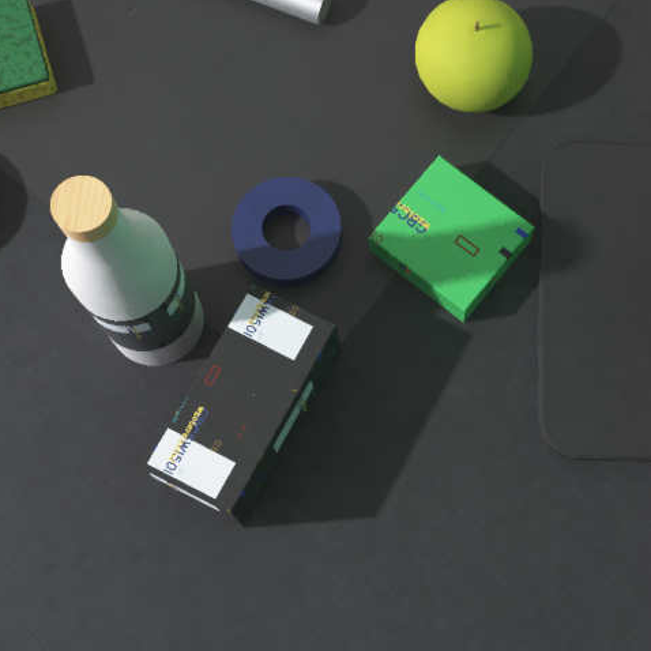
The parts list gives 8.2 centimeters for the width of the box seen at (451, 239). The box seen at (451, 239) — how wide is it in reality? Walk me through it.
Physical size ≈ 8.2 cm, as given
So the width is 8.2 cm.
